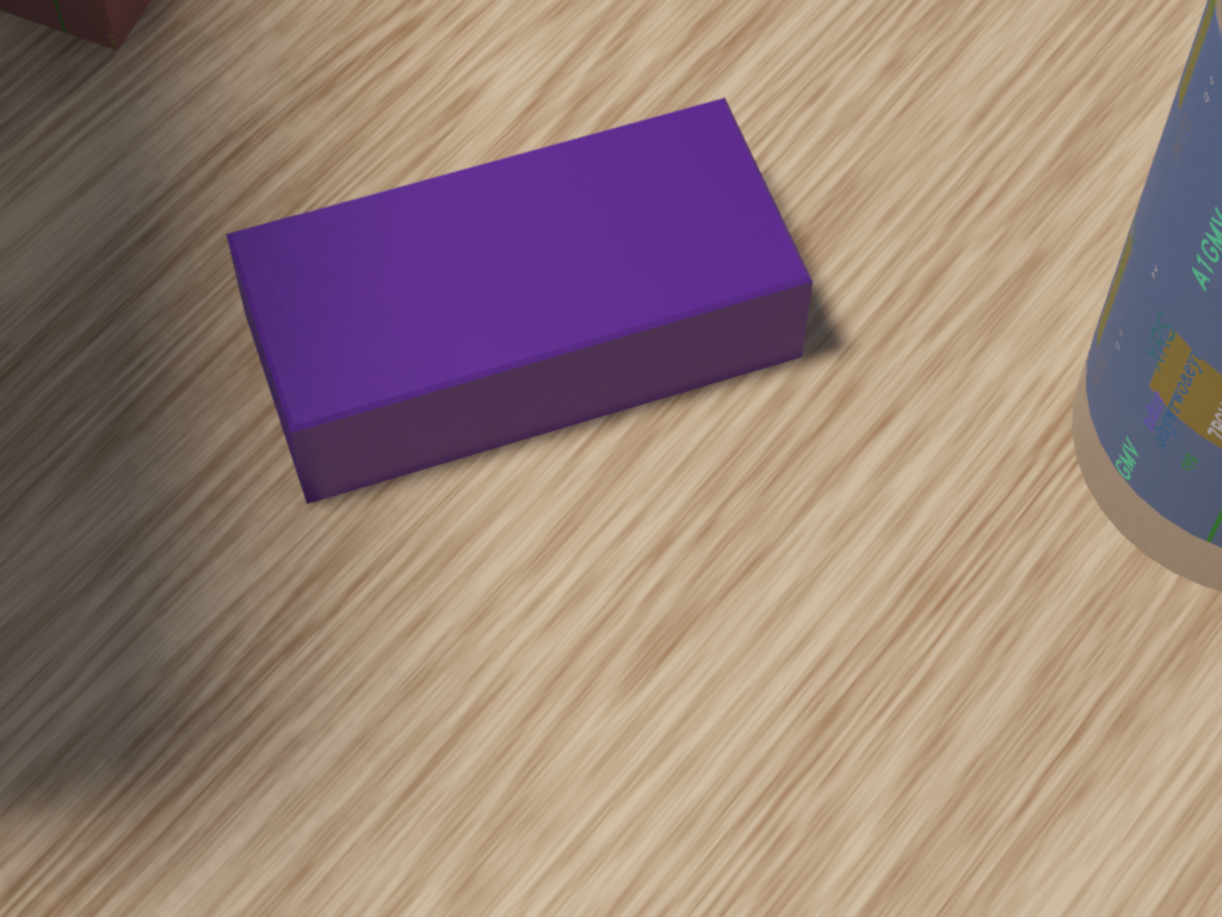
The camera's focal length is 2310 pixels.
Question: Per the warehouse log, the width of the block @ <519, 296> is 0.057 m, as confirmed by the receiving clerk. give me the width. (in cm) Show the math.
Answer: Real size ≈ 5.7 cm (from the question)
No estimate is needed, so the answer is 5.7 cm.
